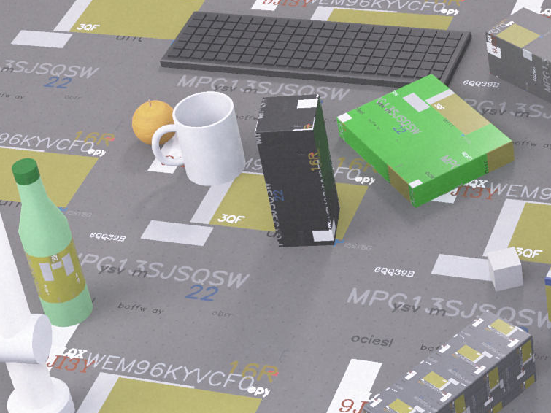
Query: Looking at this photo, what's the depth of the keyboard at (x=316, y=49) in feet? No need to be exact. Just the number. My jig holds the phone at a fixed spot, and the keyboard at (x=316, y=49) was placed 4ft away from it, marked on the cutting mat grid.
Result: 4
